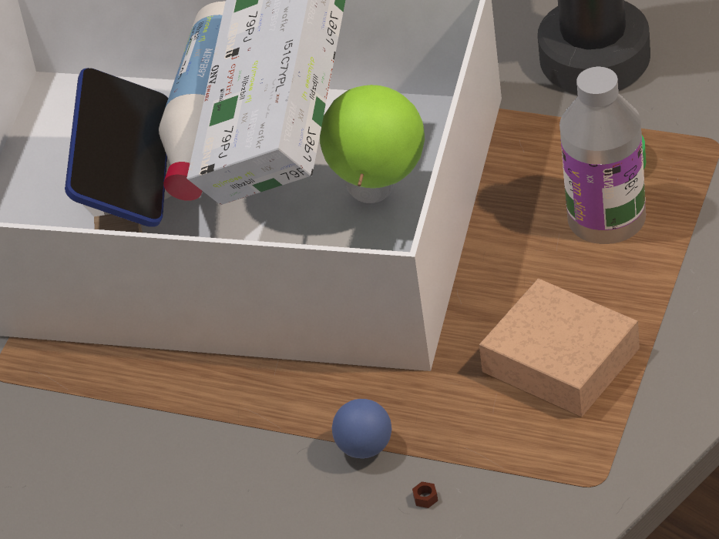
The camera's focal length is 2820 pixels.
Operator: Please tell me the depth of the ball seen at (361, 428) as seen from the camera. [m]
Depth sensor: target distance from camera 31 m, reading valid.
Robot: That 31 m doesn't fit this picture. I'd estimate 2 m.
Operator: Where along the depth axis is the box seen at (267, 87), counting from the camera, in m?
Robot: around 2.09 m
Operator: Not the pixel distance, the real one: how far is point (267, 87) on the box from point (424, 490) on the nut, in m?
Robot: around 0.33 m
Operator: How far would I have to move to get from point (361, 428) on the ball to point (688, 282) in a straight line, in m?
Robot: around 0.29 m
